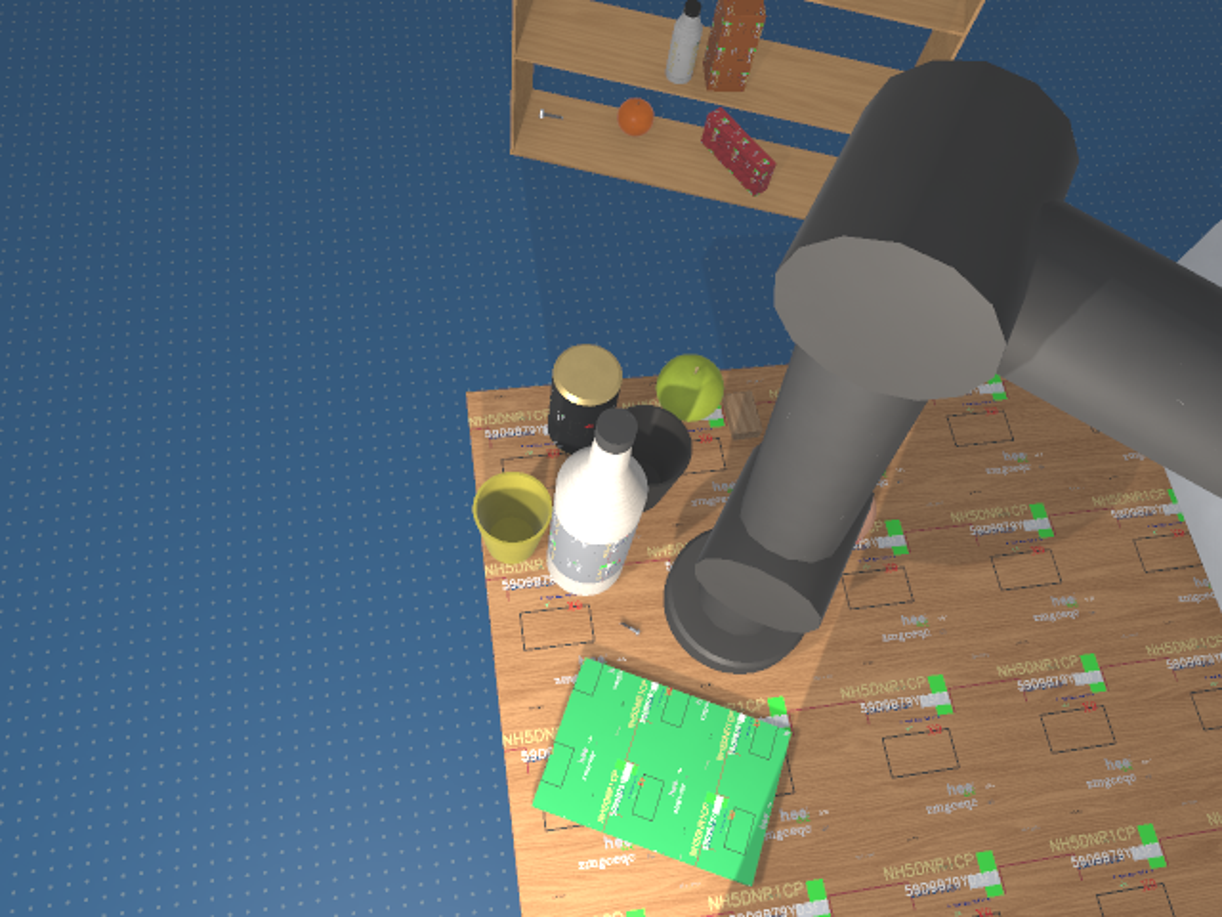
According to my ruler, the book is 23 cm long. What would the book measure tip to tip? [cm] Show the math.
Physical size ~ 23.0 cm, as given
So the length is 23.0 cm.
